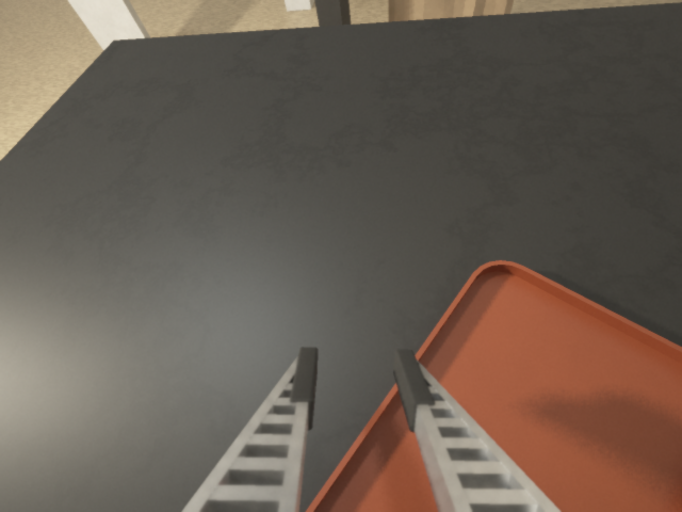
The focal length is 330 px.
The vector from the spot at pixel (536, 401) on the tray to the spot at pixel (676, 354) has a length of 6.4 cm.
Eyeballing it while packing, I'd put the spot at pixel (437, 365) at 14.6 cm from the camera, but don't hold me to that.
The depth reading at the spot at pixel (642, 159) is 21 cm.
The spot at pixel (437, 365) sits 16 cm from the camera.
